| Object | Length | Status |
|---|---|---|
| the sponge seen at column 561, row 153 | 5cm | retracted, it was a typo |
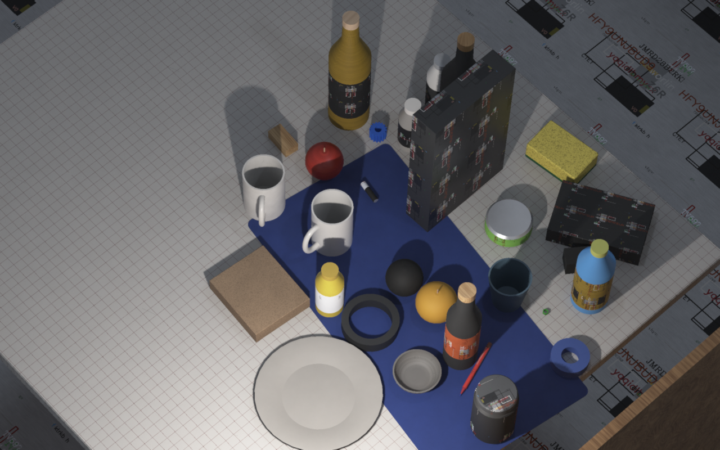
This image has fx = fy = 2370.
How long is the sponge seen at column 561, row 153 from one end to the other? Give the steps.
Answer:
Depth ≈ 427.1 cm
Edge pixels: (535, 135), (588, 173)
Span in the image = sqrt((588 - 535)^2 + (173 - 135)^2) = 65 px
Physical span = depth * span in the image / focal length = 427.1 * 65 / 2370 = 11.7 cm
